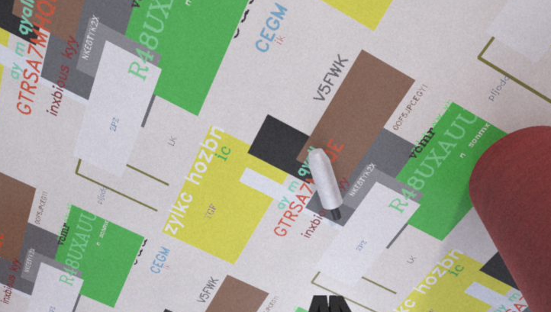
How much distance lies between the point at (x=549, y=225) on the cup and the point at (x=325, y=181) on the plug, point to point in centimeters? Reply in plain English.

~10 cm

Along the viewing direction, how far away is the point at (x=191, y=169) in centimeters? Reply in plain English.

The camera is 20.8 cm from the point at (x=191, y=169).

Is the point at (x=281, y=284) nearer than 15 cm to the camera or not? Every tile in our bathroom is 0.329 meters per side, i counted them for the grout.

no

